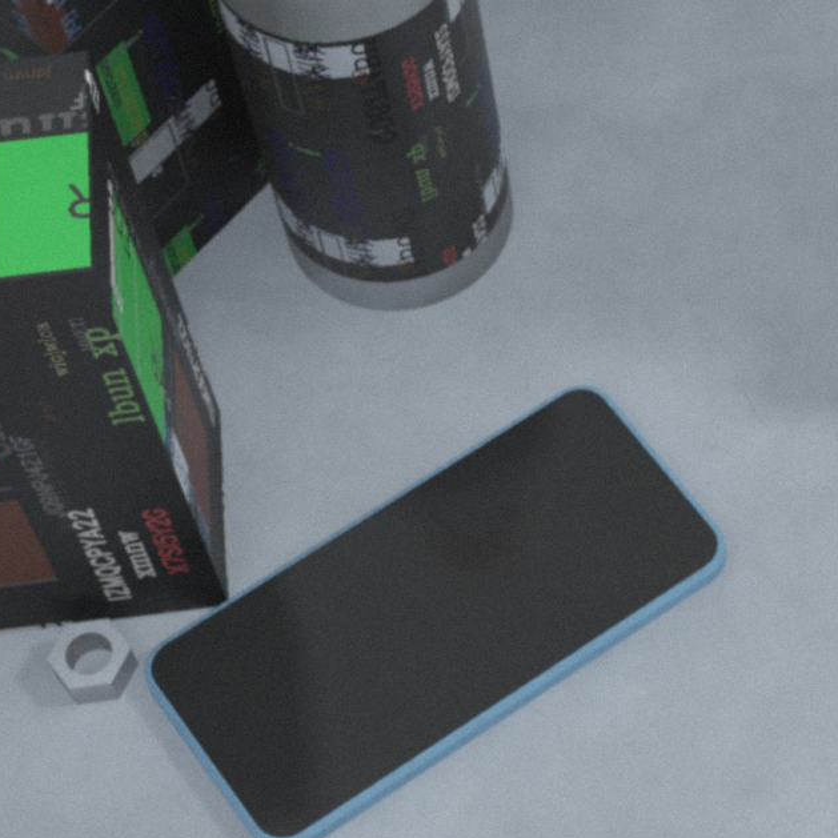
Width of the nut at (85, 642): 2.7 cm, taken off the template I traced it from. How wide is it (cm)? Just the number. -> 2.7
